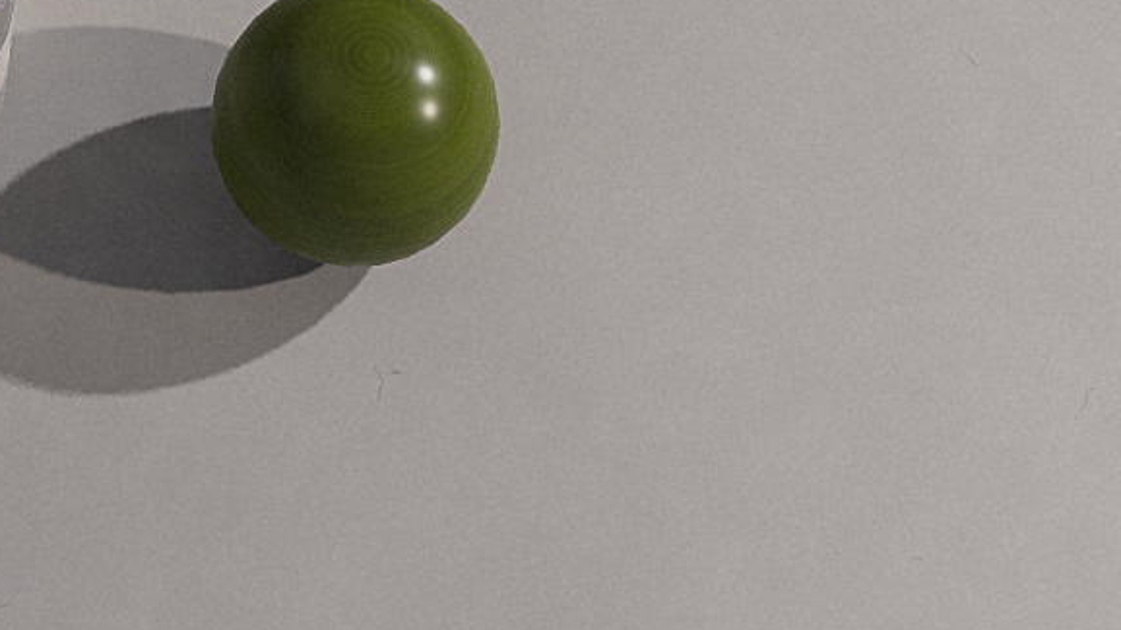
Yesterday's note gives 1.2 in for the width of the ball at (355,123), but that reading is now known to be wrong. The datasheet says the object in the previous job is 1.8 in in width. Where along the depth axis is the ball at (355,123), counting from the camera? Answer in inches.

36.8

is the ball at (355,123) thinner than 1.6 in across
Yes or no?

No.

